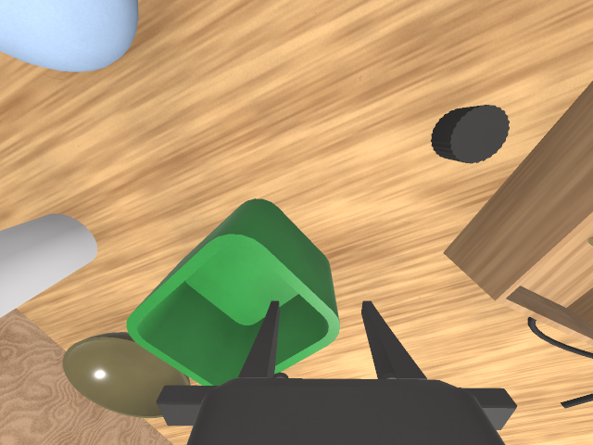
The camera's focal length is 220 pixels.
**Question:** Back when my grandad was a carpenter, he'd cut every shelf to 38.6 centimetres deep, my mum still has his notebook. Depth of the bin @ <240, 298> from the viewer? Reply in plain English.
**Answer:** The camera is 17.8 centimetres from the bin @ <240, 298>.

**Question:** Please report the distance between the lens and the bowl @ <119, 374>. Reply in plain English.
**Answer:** About 21.9 centimetres.

